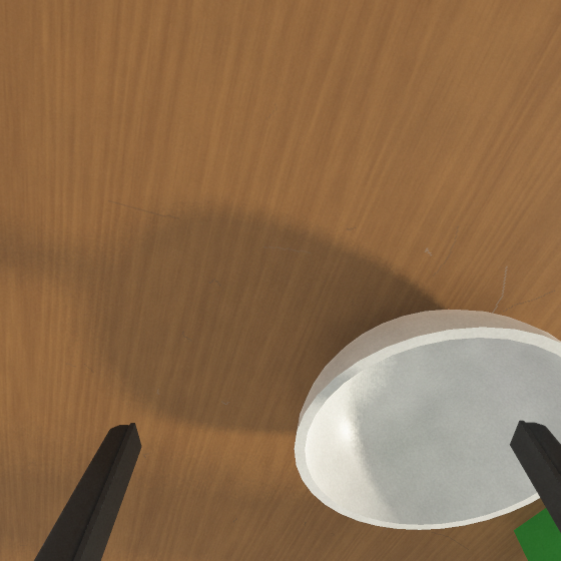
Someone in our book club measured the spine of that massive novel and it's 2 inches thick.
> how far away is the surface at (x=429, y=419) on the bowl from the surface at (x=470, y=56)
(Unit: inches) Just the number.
4.5
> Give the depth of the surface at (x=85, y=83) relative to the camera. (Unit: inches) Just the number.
3.6
